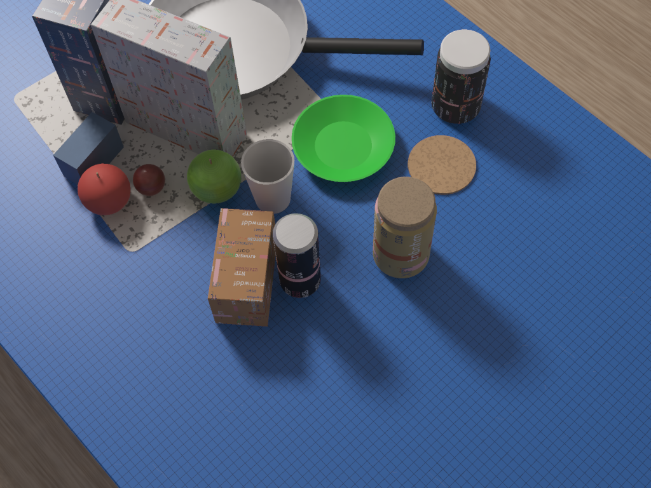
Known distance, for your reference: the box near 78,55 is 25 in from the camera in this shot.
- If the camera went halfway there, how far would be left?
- 12.5 in
